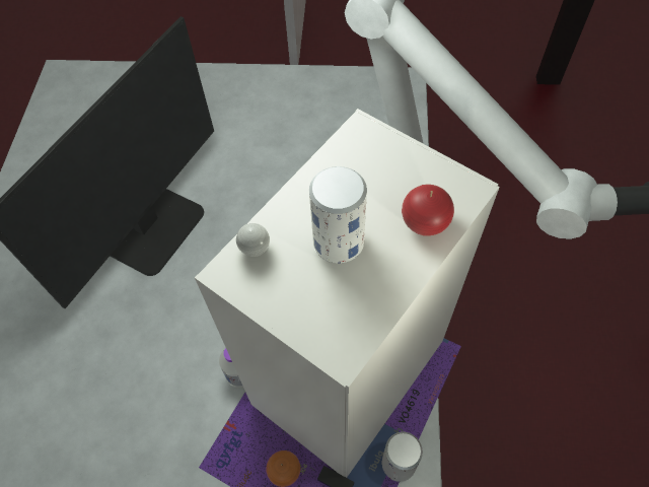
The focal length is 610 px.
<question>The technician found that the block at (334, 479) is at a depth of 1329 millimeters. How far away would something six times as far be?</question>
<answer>It works out to 7974 millimeters.</answer>
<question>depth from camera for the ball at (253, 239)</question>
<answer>The depth is 864 millimeters.</answer>
